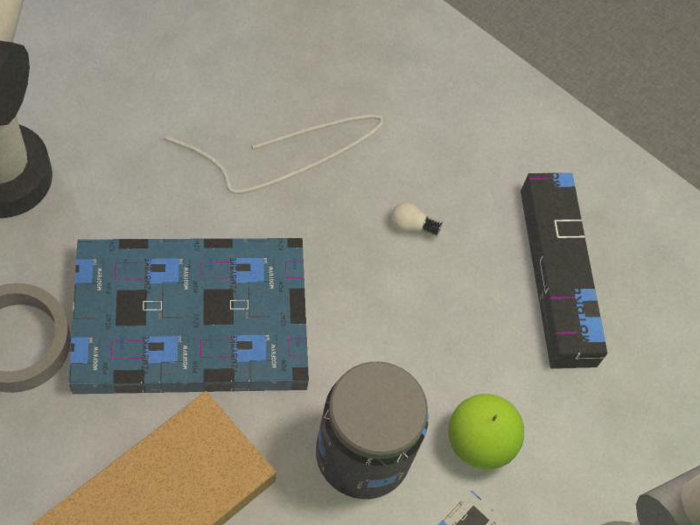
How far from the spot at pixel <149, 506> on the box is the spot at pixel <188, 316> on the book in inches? 7 inches
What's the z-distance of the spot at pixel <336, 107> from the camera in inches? 45.6 inches
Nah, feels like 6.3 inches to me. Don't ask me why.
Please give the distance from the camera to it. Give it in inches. 45.6 inches
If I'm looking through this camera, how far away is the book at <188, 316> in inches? 39.6 inches
